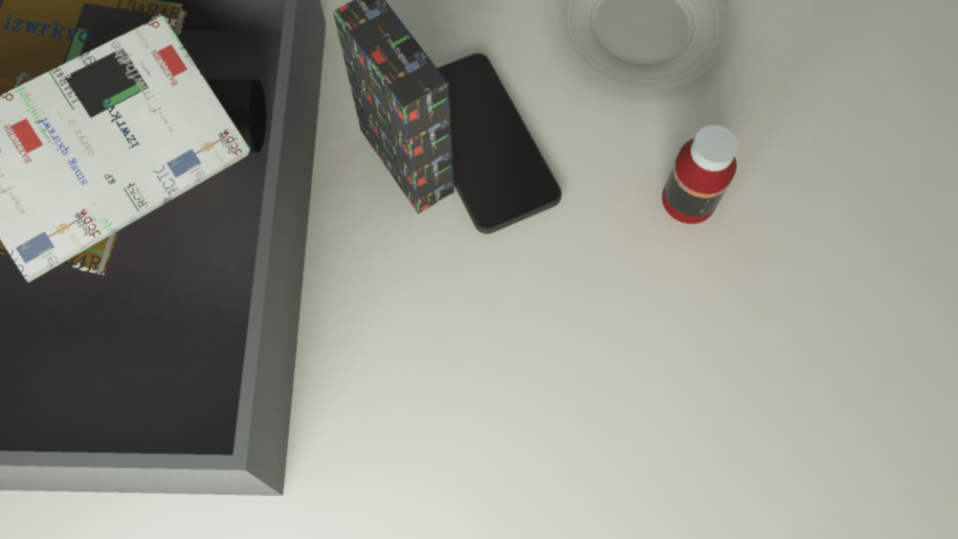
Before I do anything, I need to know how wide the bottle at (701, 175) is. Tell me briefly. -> roughly 4.2 cm
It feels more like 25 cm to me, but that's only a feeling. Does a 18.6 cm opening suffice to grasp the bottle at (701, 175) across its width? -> yes
